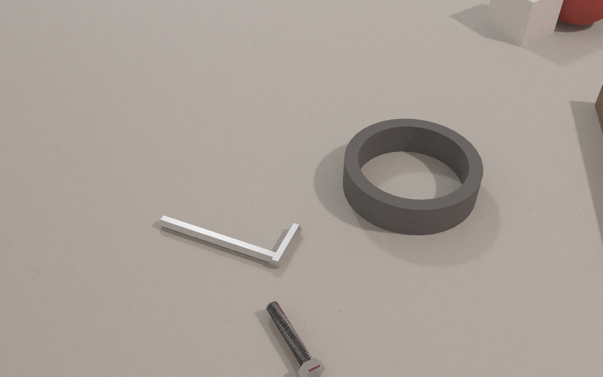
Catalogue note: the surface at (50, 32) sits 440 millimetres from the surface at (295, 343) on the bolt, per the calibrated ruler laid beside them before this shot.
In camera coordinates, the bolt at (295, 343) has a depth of 371 millimetres.
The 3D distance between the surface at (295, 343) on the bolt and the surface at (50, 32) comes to 440 millimetres.
